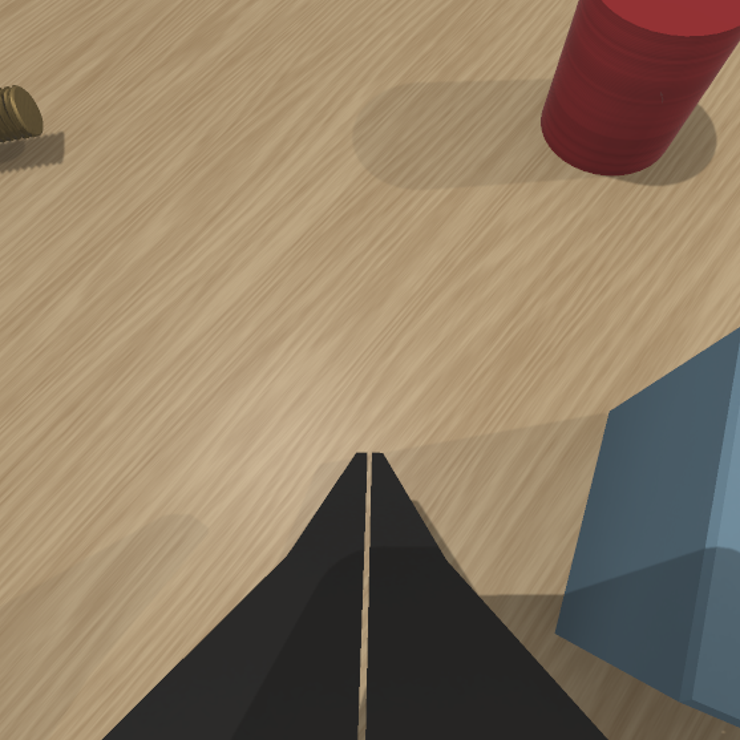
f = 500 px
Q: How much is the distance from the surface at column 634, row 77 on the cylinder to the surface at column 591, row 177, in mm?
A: 36
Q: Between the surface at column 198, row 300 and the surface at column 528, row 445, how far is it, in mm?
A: 109
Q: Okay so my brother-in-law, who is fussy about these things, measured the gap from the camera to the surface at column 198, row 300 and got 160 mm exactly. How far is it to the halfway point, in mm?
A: 80
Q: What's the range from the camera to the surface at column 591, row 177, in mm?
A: 168
